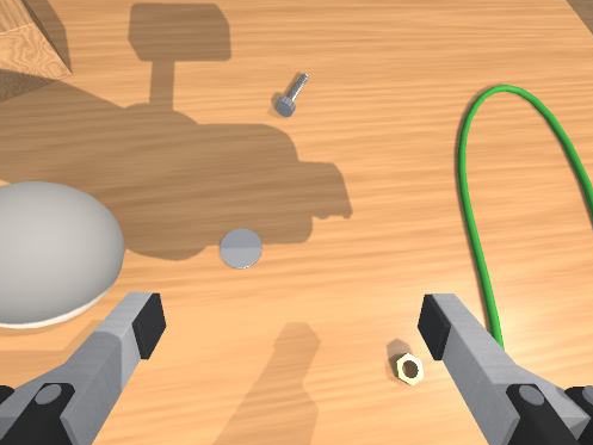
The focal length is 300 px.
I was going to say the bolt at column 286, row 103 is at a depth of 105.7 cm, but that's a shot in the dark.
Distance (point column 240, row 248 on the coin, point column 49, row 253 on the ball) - 8.9 cm
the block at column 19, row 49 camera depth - 20 cm
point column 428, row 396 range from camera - 15.6 cm
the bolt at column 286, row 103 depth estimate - 21.4 cm
